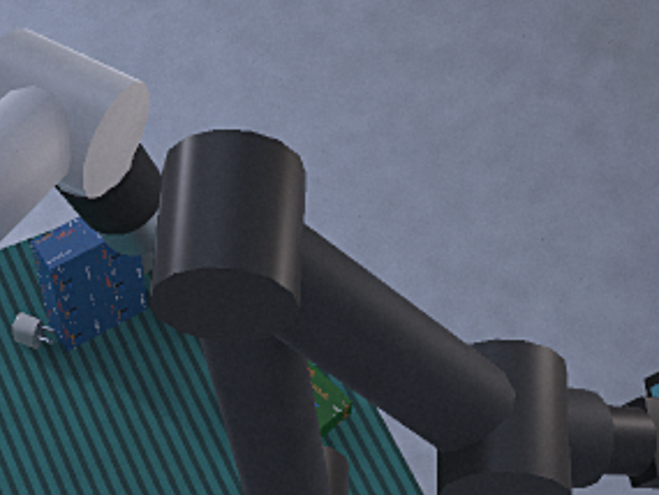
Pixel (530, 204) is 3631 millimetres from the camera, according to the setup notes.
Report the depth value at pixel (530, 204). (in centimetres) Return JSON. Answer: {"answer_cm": 363.1}
